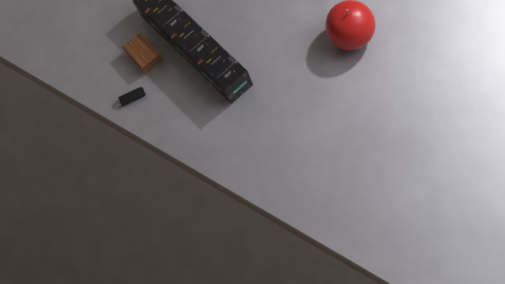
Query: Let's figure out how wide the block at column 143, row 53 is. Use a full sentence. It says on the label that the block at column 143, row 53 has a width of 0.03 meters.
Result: The true width of the block at column 143, row 53 is 0.03 meters.
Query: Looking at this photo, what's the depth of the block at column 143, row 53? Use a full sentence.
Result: Measured from the camera, the block at column 143, row 53 is 1.33 meters away.
